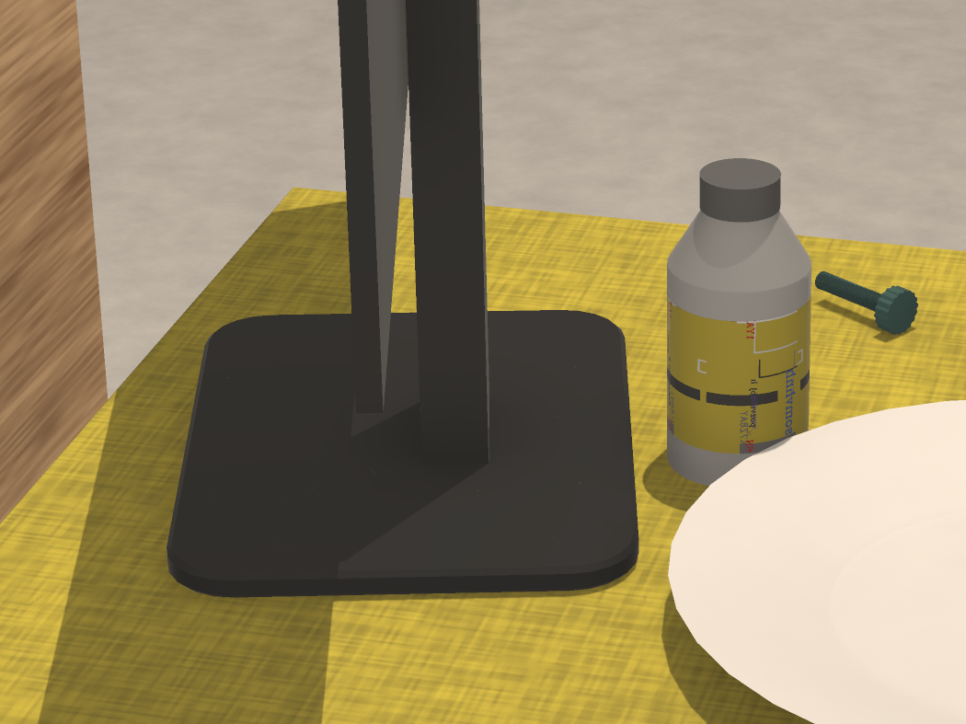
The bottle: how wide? 0.05 m
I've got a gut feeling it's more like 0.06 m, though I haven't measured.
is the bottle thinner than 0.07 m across yes
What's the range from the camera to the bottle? 1.25 m
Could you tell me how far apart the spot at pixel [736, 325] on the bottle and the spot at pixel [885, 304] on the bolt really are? 0.16 m
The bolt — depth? 1.4 m
